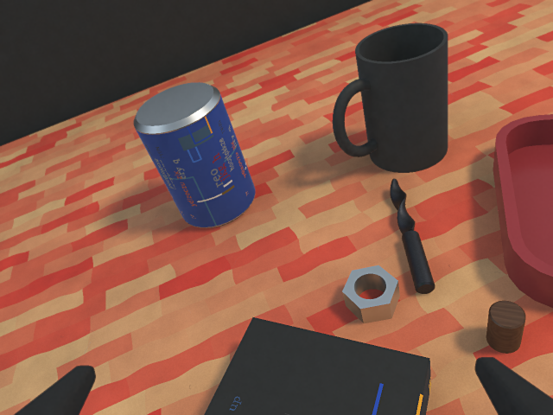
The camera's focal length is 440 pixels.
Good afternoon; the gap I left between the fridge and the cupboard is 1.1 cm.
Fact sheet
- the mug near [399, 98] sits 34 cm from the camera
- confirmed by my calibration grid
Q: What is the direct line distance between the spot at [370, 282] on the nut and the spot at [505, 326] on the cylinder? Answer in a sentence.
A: It comes to 8.9 cm.
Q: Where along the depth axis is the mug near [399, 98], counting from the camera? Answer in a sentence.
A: No need to estimate: it's 34 cm.
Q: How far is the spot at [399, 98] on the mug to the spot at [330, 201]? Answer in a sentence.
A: It comes to 10.2 cm.
